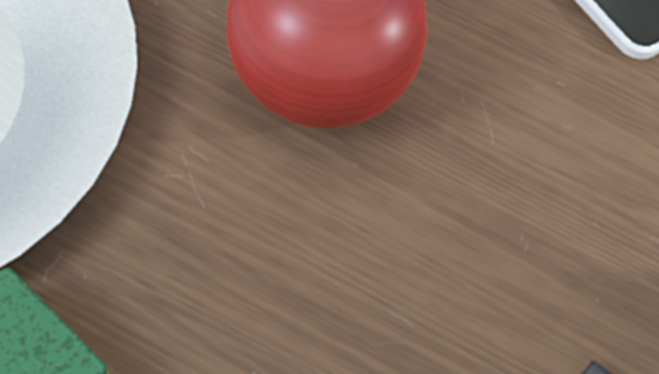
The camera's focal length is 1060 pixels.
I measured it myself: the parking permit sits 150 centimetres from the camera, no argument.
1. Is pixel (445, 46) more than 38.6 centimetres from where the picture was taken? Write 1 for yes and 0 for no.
1
